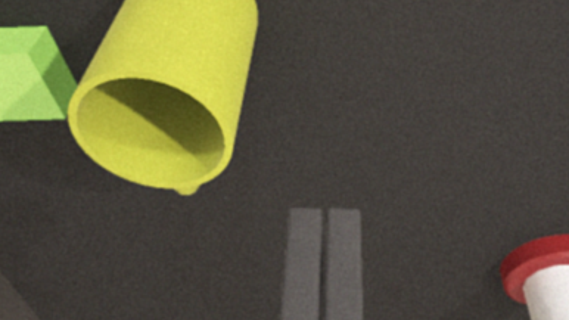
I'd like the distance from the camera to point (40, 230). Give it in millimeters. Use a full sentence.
Seen from the camera, point (40, 230) lies at a depth of 449 mm.
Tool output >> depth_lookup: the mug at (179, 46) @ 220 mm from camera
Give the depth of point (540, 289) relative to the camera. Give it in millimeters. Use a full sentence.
The camera sees point (540, 289) at a depth of 419 mm.
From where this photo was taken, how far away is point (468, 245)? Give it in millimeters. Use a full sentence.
In camera coordinates, point (468, 245) has a depth of 443 mm.
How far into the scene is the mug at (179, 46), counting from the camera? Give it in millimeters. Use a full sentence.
The camera is separated from the mug at (179, 46) by 220 mm.
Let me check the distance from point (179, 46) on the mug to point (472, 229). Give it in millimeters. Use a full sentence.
The direct distance between point (179, 46) on the mug and point (472, 229) works out to 310 mm.
